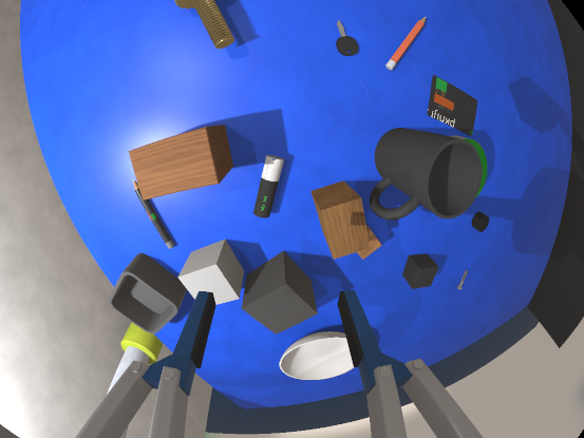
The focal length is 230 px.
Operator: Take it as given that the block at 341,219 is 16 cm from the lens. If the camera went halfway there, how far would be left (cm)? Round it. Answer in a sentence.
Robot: It works out to 8 cm.
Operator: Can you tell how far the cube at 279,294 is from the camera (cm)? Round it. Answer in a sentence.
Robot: That's 18 cm.
